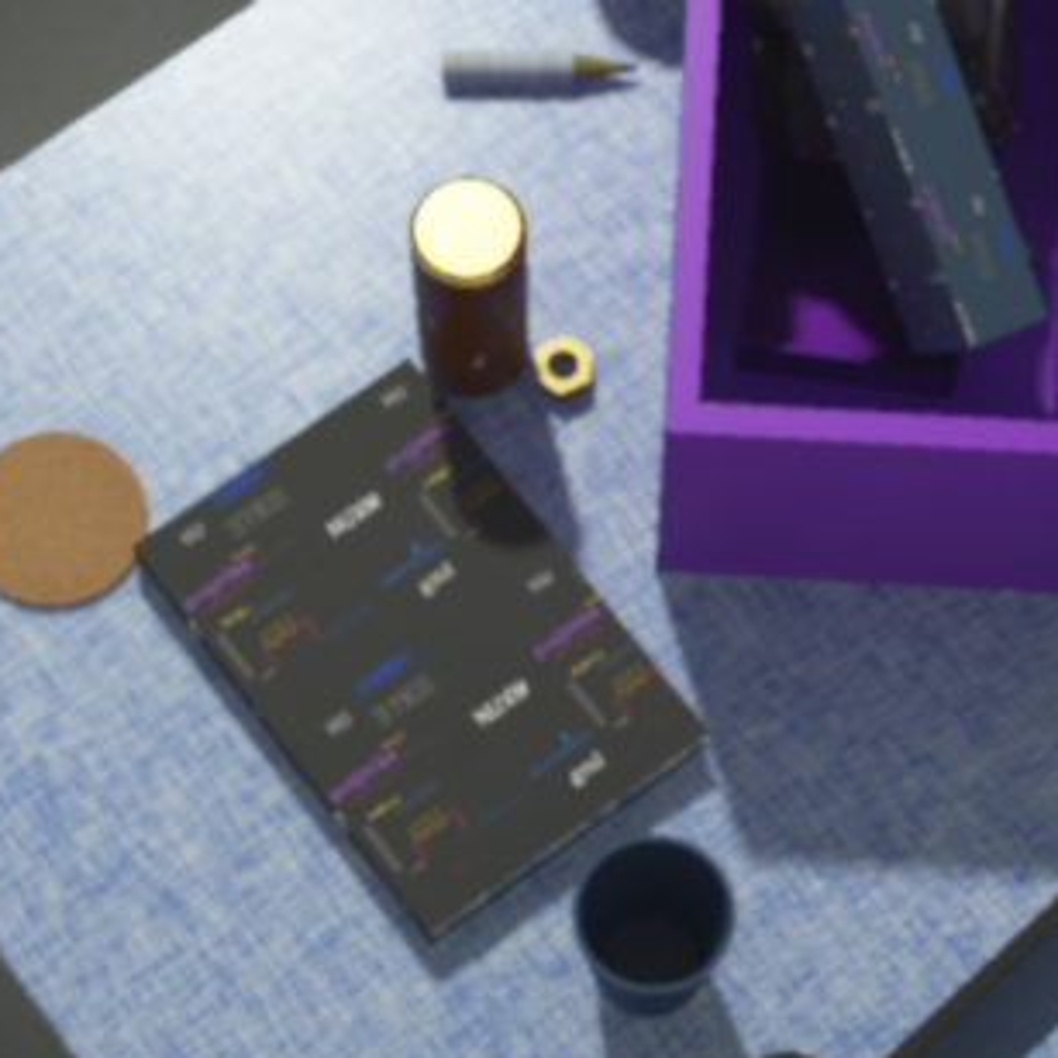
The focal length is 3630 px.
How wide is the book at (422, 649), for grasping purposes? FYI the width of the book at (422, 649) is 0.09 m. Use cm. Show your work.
Actual size ≈ 9.0 cm (as stated)
So the width is 9.0 cm.
